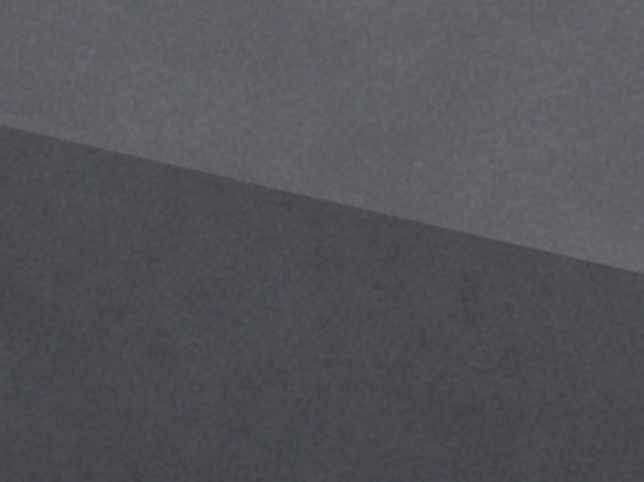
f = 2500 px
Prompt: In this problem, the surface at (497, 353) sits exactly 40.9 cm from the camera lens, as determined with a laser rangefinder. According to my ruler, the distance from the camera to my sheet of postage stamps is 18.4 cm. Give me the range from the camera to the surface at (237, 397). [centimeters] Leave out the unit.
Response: 43.3

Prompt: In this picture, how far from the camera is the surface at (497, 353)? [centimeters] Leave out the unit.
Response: 40.9

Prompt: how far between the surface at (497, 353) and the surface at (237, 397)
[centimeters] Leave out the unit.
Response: 5

